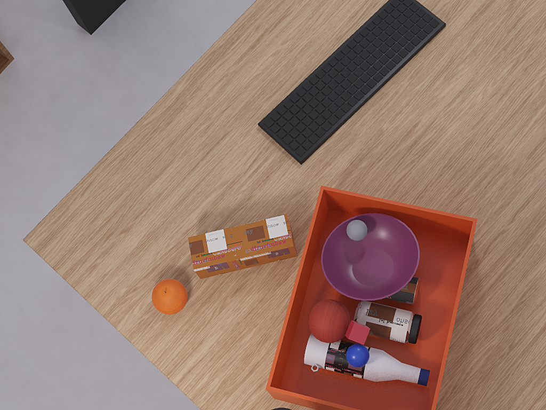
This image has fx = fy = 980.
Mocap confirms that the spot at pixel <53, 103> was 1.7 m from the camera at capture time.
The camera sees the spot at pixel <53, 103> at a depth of 1.7 m.
